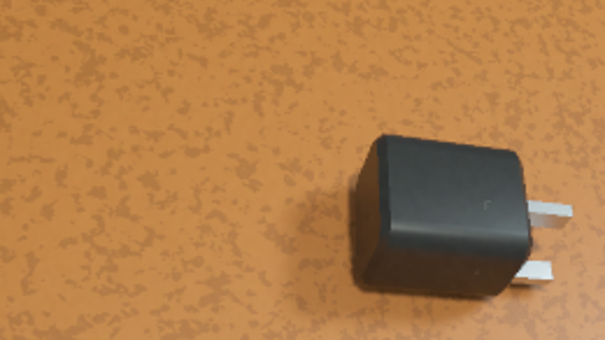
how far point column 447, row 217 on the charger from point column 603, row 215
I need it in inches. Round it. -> 3 inches.
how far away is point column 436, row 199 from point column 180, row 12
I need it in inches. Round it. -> 5 inches.
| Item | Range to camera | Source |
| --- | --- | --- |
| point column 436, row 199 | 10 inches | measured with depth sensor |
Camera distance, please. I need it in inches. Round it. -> 10 inches.
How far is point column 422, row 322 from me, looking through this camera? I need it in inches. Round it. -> 11 inches.
